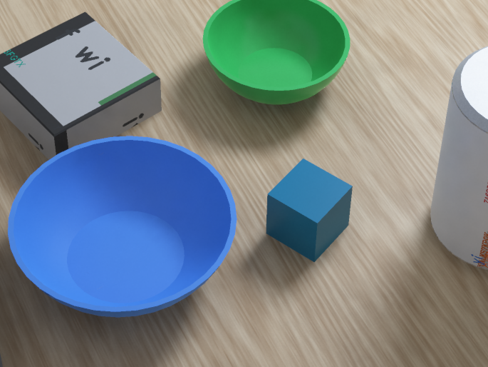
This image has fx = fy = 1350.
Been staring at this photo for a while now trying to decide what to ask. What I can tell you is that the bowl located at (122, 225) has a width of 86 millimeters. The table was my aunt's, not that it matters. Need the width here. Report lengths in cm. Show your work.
Real size = 8.6 cm (given)
No estimate is needed, so the answer is 8.6 cm.
